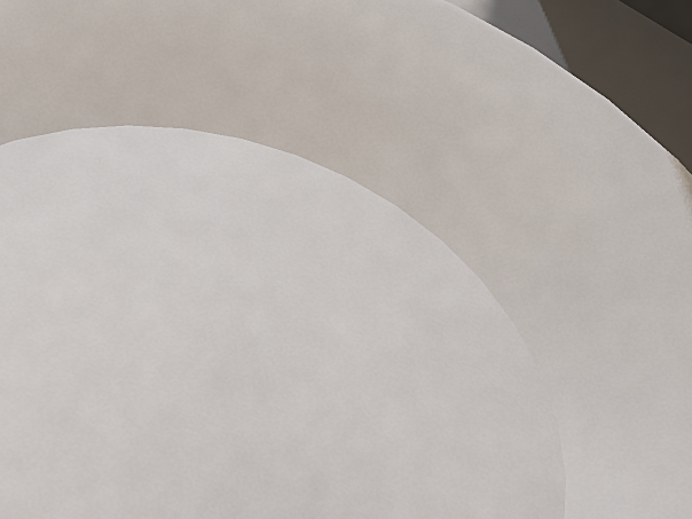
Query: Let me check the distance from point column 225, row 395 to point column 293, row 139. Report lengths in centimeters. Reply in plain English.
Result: It's about 7.4 cm.
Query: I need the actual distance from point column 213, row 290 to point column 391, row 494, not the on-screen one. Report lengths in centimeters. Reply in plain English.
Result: Approximately 5.5 cm.
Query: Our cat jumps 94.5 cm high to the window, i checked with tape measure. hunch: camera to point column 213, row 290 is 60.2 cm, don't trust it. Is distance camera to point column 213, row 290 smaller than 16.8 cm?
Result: No.
